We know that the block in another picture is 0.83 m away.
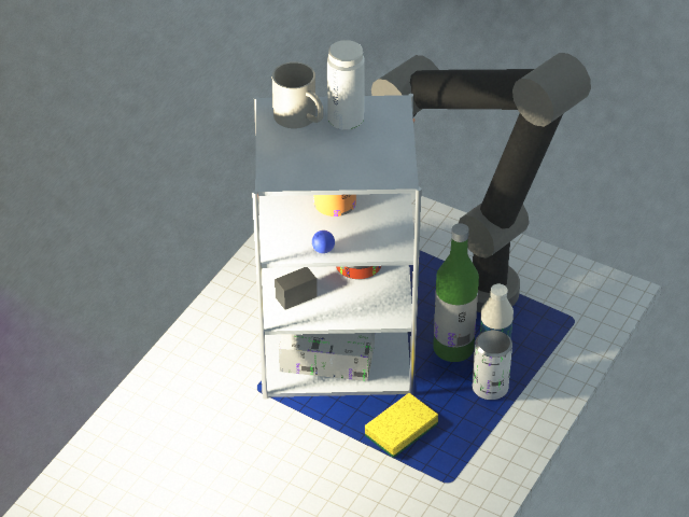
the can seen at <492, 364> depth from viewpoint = 3.28 m
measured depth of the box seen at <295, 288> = 3.25 m
